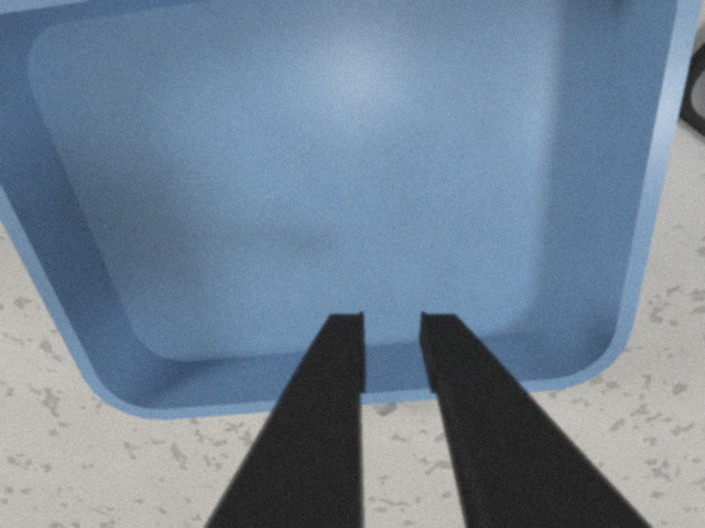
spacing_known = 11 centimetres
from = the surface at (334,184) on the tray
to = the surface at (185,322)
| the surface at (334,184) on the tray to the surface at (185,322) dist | 11 centimetres |
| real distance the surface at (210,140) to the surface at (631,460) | 31 centimetres |
